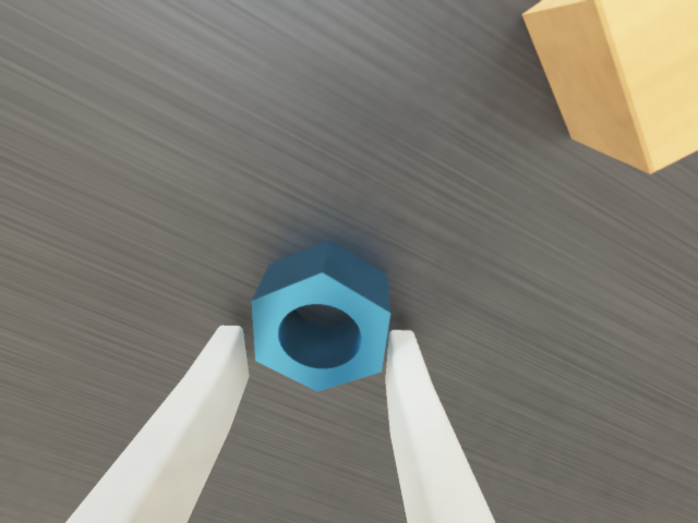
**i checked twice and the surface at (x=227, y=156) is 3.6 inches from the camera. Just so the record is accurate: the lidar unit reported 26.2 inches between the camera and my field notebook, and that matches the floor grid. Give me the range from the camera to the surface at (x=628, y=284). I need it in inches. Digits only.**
4.1

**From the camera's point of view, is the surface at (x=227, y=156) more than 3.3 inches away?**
Yes

